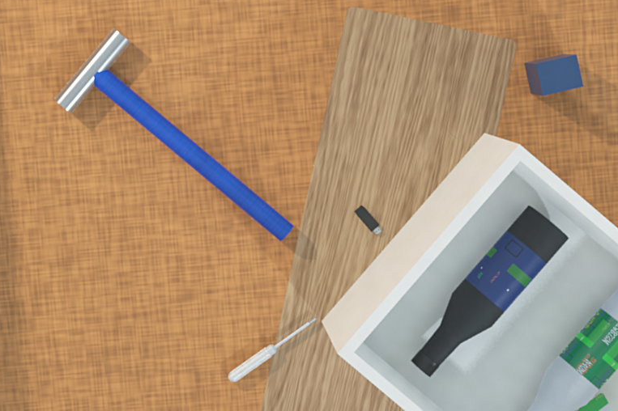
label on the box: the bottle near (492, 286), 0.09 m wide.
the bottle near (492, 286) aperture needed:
0.09 m
